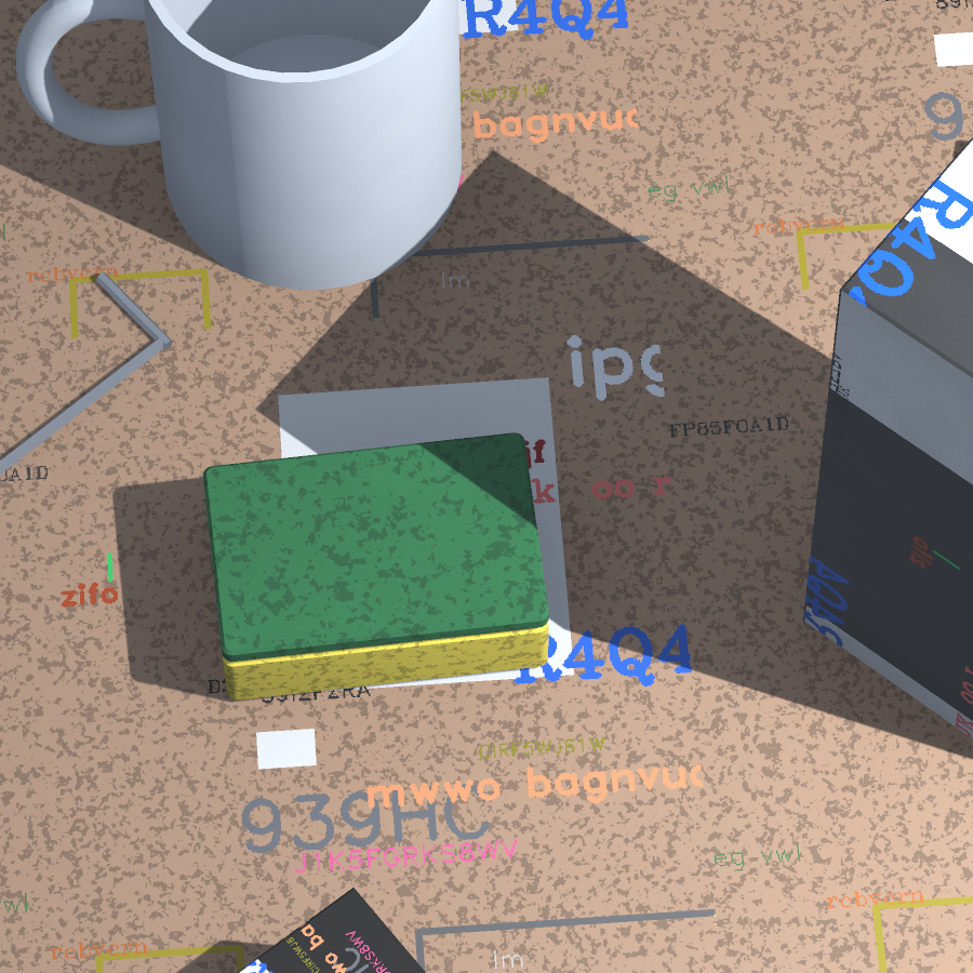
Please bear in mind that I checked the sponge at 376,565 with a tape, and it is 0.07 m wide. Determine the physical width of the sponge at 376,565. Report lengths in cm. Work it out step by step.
Actual size = 7.0 cm (as stated)
Answer: 7.0 cm
